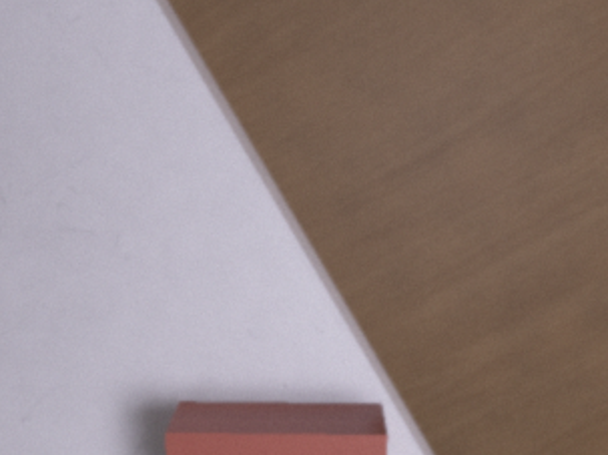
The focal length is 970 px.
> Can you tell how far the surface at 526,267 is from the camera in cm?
107
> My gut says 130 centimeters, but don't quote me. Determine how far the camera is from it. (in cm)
107
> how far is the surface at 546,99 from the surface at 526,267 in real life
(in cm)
18
